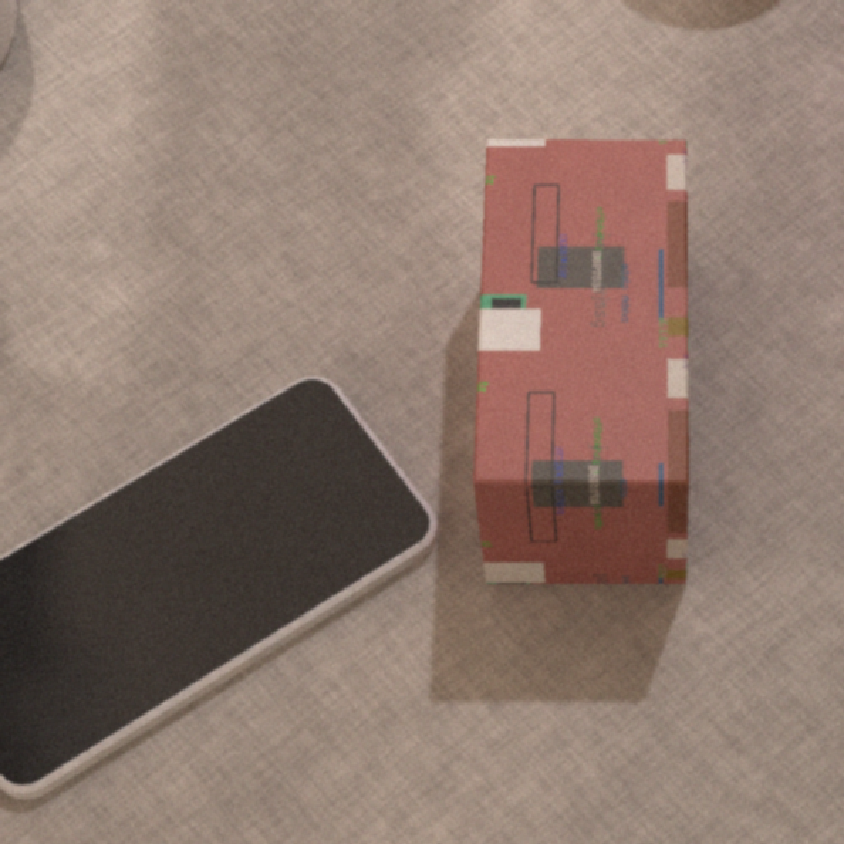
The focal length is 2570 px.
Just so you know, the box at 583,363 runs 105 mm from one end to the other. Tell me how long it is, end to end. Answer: 105 mm.
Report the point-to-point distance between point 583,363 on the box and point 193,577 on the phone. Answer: 108 mm.
